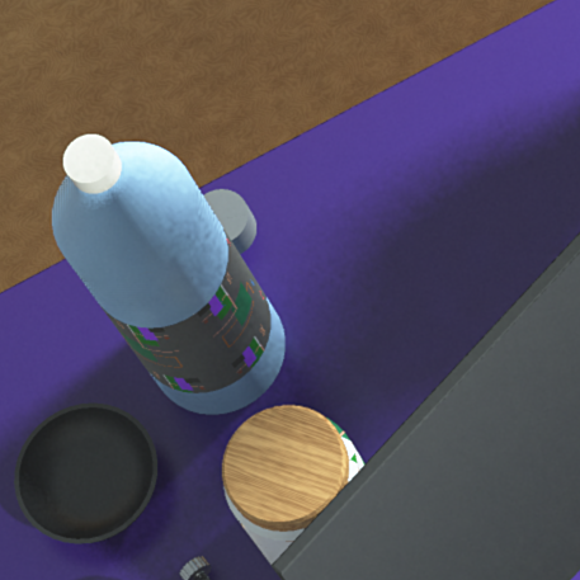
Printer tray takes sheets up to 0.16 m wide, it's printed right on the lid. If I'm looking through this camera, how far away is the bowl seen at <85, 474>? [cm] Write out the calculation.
Actual span ≈ 9.0 cm
Edges: (15, 472), (156, 472)
Span in pixels = 156 − 15 = 141 px
Focal length ≈ 4160 px
Depth = focal length × actual span / span in pixels = 4160 × 9.0 / 141 = 265.5 cm
